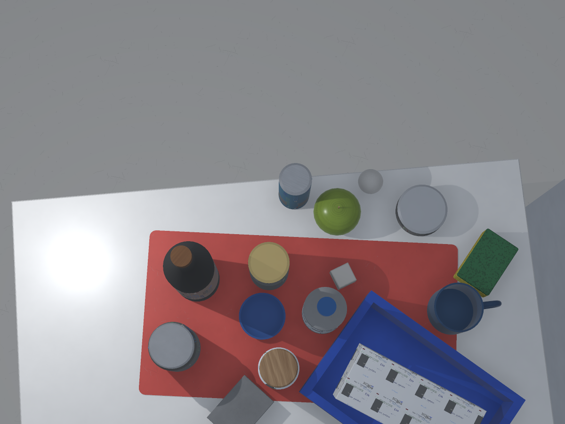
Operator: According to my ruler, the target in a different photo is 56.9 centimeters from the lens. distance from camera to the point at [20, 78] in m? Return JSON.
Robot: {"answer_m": 2.71}
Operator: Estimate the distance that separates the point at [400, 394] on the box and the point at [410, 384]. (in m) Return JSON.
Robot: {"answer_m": 0.02}
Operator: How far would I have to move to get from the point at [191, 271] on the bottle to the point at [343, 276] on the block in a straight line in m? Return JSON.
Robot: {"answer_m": 0.31}
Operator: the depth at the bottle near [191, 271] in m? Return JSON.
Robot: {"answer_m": 1.45}
